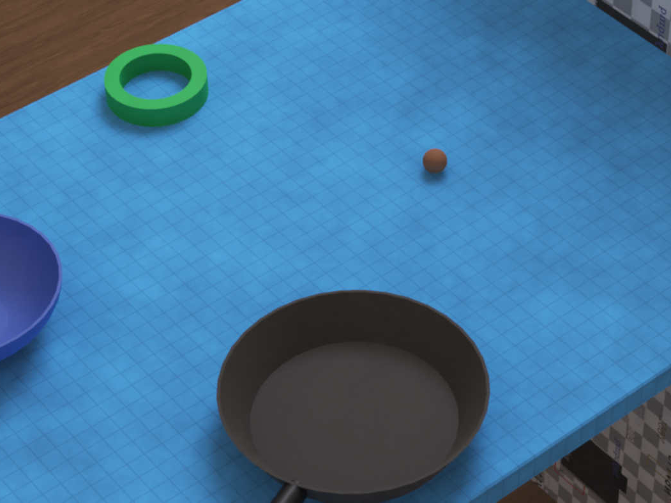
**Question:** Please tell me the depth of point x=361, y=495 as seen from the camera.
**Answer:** 1.7 meters

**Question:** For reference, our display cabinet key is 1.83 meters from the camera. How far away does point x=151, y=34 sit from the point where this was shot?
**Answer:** 3.63 meters

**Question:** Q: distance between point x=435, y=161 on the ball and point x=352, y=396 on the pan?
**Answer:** 0.31 meters

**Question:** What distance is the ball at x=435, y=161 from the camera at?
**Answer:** 2.02 meters

